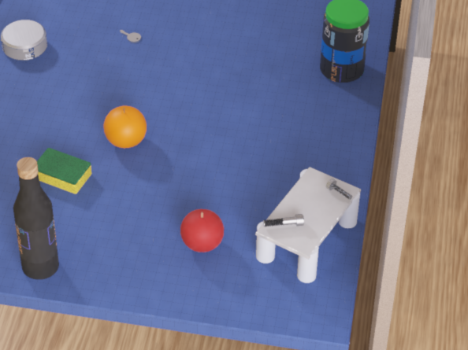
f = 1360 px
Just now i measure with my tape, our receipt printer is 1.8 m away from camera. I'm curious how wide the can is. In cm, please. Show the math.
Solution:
Distance from the camera ≈ 252.7 cm
Edges: (1, 42), (46, 37)
Size in pixels = √((46 - 1)² + (42 - 37)²) = 45 px
Real size = distance from the camera · size in pixels / focal length = 252.7 · 45 / 1360 = 8.4 cm
